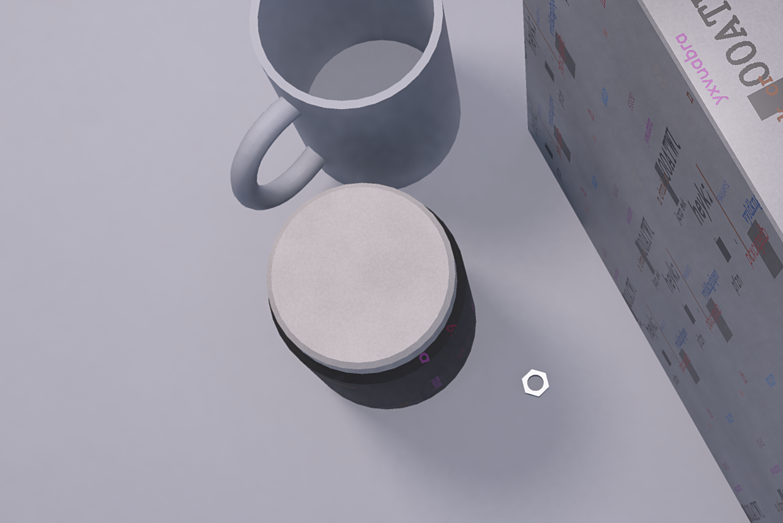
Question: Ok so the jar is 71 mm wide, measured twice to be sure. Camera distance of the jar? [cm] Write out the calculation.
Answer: True size ≈ 7.1 cm (given)
Edge pixels: (274, 322), (465, 271)
Size in pixels = √((465 − 274)² + (322 − 271)²) = 198 px
Focal length ≈ 1480 px
Distance from the camera = focal length × true size / size in pixels = 1480 × 7.1 / 198 = 53.1 cm
